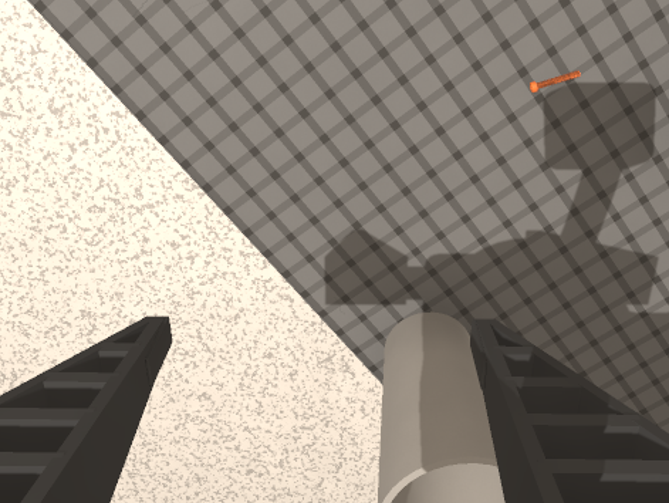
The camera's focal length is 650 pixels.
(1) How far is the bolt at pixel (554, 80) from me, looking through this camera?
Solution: Close to 275 mm.
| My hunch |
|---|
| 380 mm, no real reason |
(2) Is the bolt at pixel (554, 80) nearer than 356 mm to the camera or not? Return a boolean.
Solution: True
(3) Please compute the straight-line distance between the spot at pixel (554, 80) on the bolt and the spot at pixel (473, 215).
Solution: Just about 72 mm.
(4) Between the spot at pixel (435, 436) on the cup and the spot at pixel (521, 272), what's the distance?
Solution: ~113 mm
